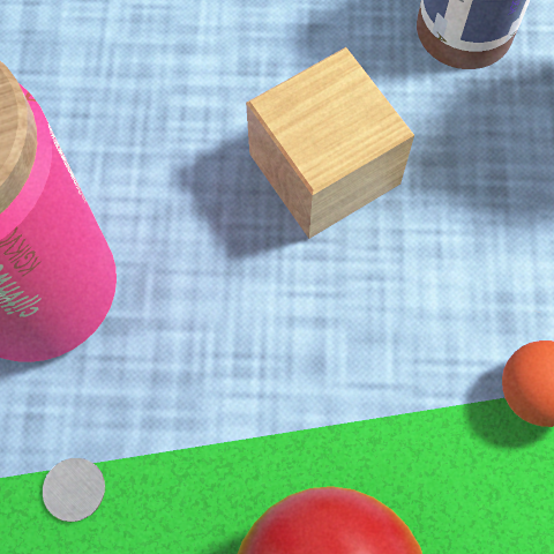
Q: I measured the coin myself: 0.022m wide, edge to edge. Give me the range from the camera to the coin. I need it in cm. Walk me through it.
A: True size ≈ 2.2 cm (given)
Edge pixels: (43, 489), (104, 489)
Size in the image = 104 - 43 = 61 px
Focal length ≈ 920 px
Distance = focal length × true size / size in the image = 920 × 2.2 / 61 = 33.2 cm
